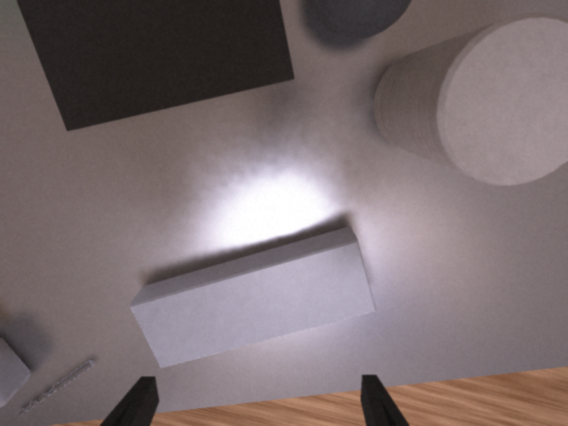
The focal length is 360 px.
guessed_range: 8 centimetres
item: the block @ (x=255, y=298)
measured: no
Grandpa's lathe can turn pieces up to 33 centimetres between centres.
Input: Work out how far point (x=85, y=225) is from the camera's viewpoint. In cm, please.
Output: Depth: 17.6 cm.
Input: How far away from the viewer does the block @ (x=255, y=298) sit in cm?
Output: About 16.6 cm.
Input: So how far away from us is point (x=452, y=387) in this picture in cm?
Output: Somewhere near 20.8 cm.
